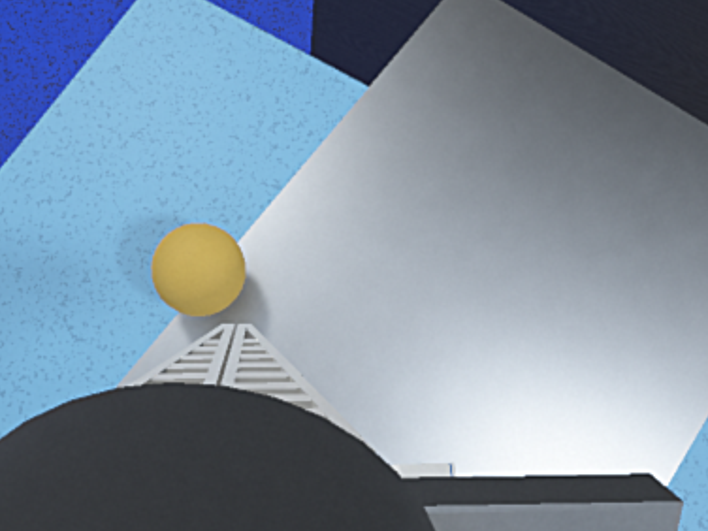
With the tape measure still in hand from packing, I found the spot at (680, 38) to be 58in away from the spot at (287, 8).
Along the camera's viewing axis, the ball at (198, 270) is 9in out.
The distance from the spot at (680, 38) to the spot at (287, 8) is 58in.
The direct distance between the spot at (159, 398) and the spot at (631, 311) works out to 12in.
